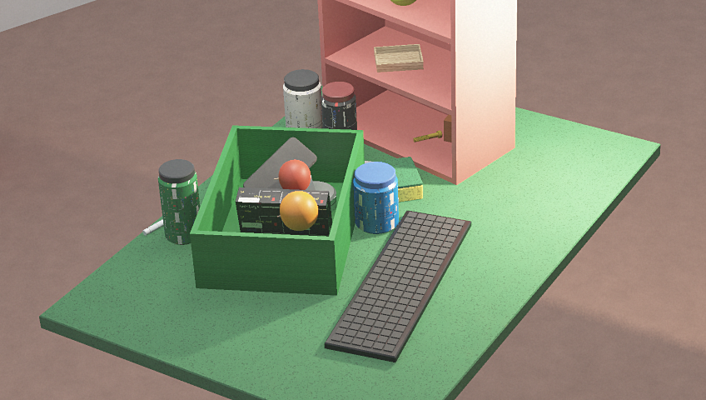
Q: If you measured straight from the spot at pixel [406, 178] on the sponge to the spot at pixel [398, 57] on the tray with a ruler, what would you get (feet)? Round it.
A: 1 foot
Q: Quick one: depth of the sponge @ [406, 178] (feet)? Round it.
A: 11 feet
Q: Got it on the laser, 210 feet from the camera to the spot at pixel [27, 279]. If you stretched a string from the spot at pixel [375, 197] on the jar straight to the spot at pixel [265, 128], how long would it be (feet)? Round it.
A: 1 foot
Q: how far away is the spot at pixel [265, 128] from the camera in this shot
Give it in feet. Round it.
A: 11 feet
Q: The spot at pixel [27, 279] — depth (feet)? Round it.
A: 210 feet can't be right. It looks like about 15 feet.
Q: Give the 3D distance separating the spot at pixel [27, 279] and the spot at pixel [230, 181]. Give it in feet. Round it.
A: 5 feet
